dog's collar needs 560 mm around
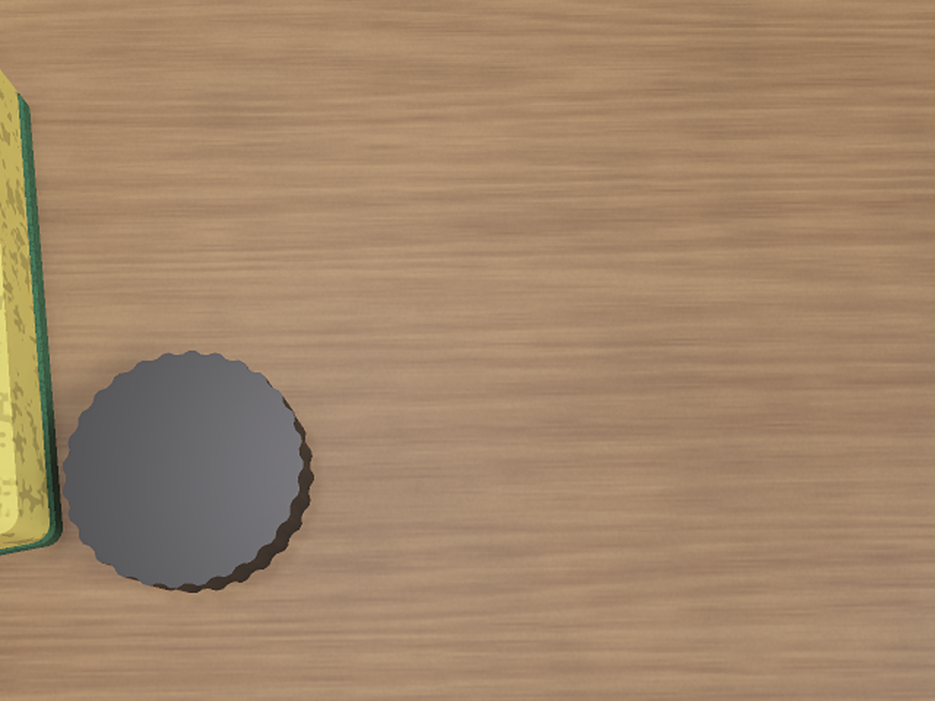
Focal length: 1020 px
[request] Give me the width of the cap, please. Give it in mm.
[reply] 46
